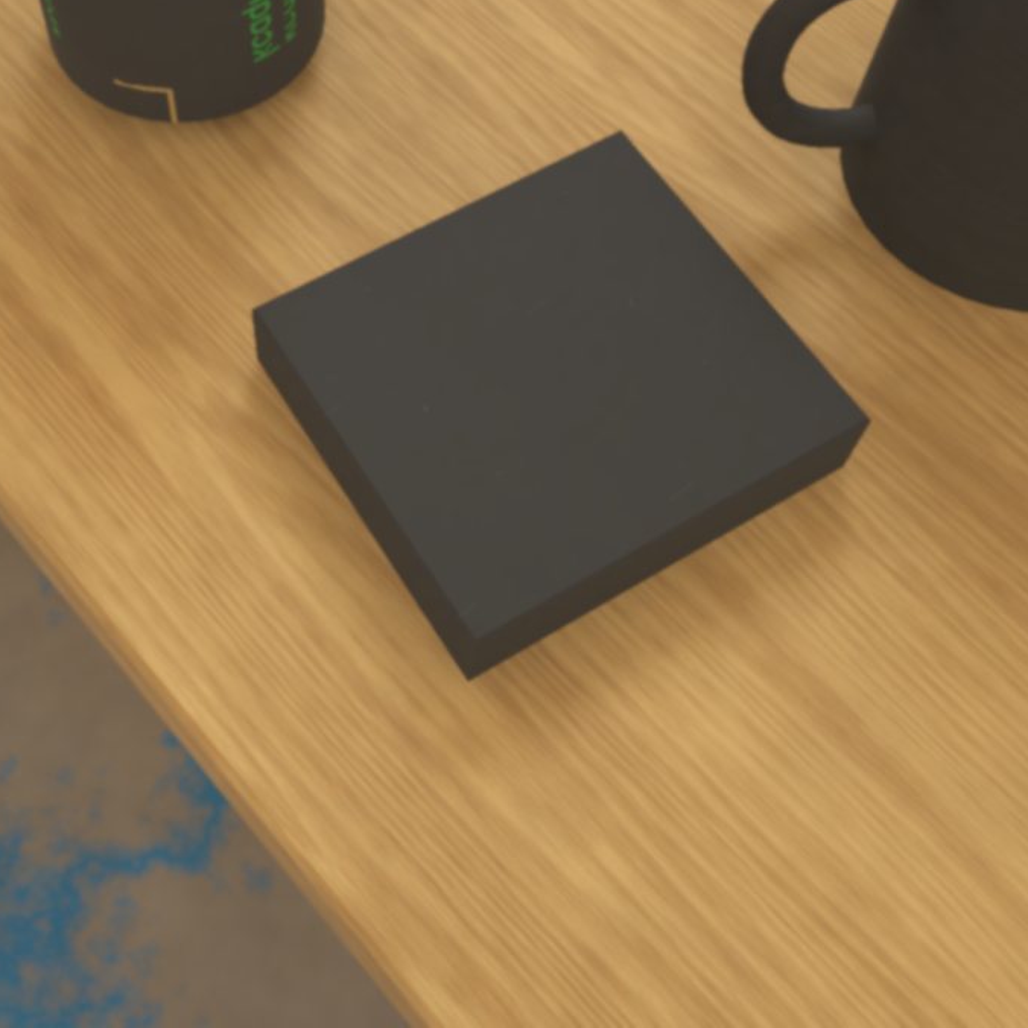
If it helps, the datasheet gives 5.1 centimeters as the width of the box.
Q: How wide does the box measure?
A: 5.1 centimeters
